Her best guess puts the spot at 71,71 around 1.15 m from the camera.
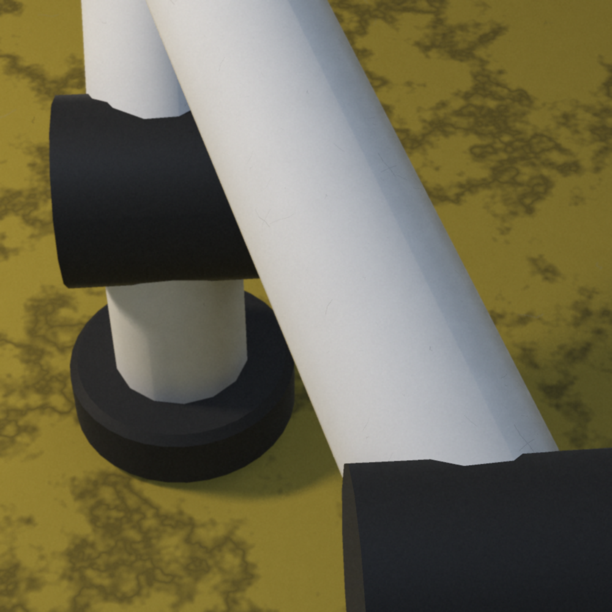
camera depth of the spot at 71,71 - 0.93 m.
